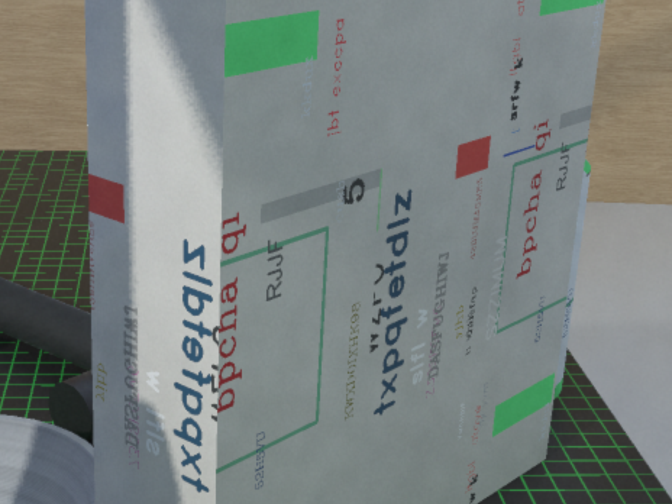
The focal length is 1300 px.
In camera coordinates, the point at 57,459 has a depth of 47 centimetres.
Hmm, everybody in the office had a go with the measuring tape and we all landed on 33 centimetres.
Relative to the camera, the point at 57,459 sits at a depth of 33 centimetres.
